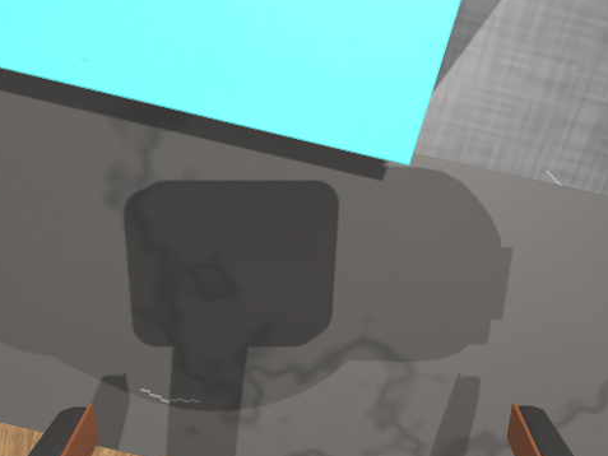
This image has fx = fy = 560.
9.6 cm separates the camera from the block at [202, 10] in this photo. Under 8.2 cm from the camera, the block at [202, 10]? no
